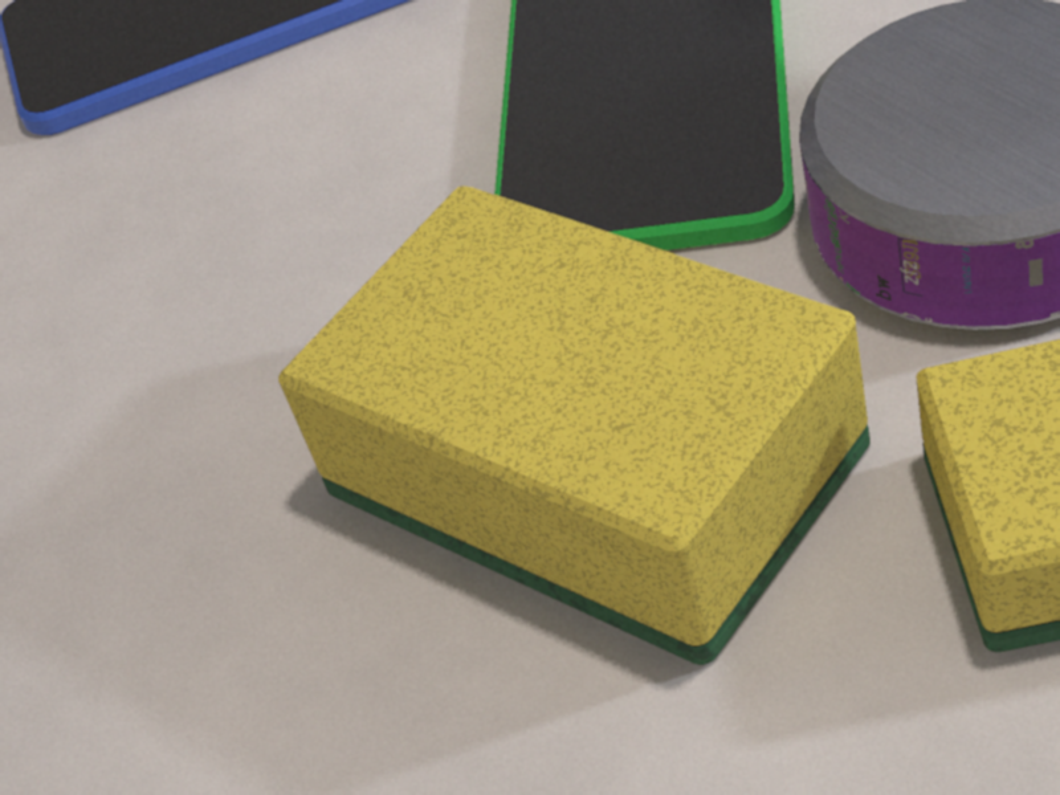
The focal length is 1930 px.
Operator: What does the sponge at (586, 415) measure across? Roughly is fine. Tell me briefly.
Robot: The sponge at (586, 415) measures 0.08 meters across.
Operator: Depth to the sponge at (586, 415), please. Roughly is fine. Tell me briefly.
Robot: The camera is separated from the sponge at (586, 415) by 0.39 meters.
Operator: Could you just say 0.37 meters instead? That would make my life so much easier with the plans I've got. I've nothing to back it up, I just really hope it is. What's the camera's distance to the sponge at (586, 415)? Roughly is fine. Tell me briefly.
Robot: The camera sees the sponge at (586, 415) at a depth of 0.39 meters.
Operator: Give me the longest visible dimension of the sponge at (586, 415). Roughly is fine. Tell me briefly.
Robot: The true length of the sponge at (586, 415), not its pixel size, is 0.11 meters.
